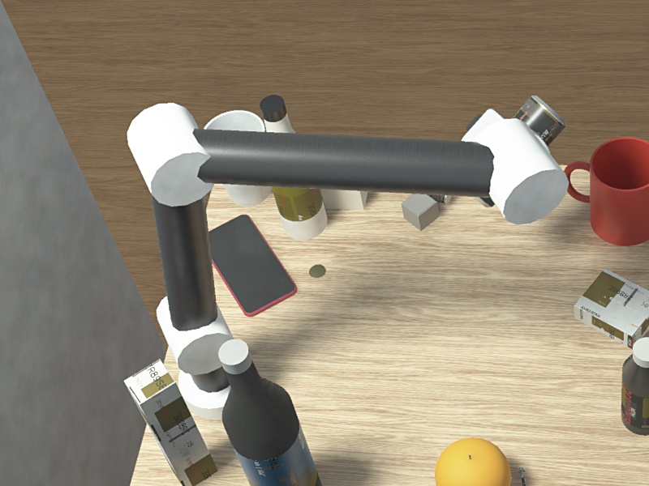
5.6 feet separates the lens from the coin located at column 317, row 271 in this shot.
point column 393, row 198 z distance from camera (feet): 5.8
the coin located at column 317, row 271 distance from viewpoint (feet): 5.6
